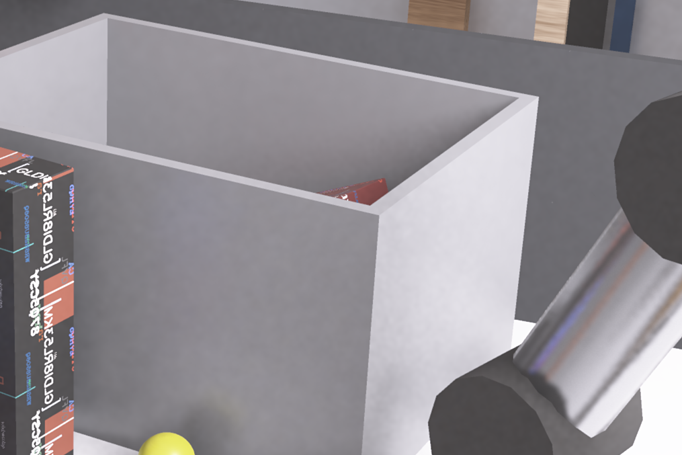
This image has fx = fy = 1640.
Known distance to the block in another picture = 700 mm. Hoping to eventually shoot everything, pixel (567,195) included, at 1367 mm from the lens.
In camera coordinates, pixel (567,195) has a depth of 1731 mm.
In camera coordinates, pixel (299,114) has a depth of 1361 mm.
